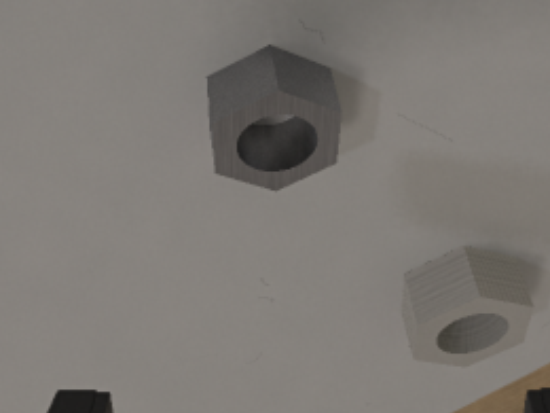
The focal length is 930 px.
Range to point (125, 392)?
Estimated at 0.285 metres.

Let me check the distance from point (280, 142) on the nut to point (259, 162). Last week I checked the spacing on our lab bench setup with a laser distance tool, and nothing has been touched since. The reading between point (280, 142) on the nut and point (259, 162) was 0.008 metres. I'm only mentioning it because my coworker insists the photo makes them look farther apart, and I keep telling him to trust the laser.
0.008 metres

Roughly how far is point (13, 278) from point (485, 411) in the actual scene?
Straight line: 2.227 metres.

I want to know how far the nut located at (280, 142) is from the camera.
That's 0.212 metres.

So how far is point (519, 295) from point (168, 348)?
It comes to 0.106 metres.

